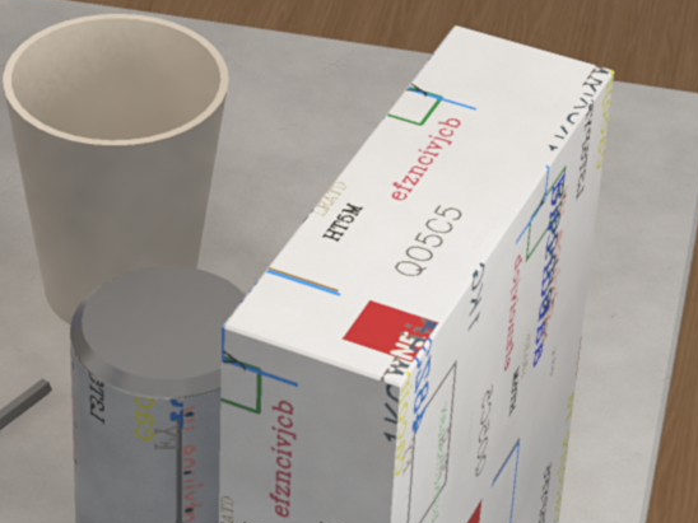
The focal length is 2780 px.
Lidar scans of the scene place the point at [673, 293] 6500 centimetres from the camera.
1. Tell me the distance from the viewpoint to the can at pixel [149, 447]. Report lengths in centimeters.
~91.4 centimetres
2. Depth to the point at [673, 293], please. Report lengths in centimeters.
About 113.6 centimetres, going by the photo. Is 6500 centimetres a typo?
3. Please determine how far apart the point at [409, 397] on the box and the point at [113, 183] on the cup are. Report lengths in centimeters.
~29.4 centimetres
